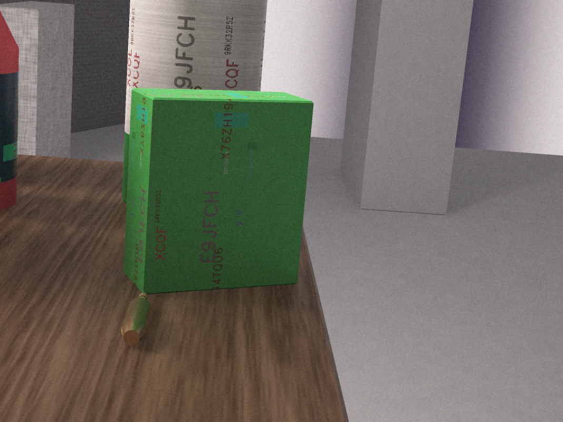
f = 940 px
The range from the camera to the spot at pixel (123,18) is 181.9 inches.
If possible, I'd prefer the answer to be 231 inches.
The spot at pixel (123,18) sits 181.9 inches from the camera.
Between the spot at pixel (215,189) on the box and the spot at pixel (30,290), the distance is 3.4 inches.
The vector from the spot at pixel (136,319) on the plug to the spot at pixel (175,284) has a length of 2.3 inches.
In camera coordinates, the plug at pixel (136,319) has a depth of 13.1 inches.
